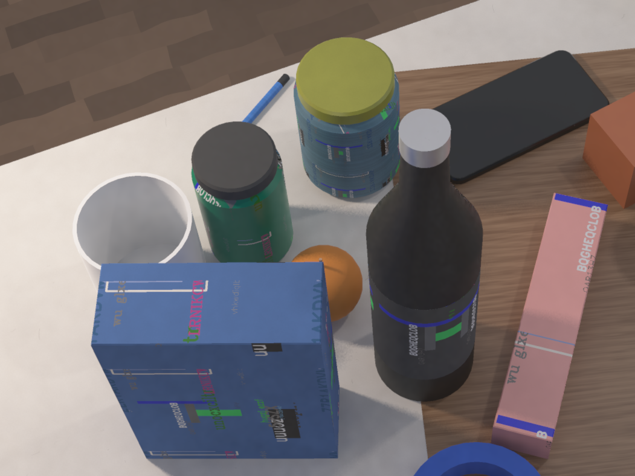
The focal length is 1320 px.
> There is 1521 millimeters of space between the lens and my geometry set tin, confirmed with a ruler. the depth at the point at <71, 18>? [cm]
241.7
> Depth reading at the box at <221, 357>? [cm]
83.2
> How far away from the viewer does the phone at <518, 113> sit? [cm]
111.4
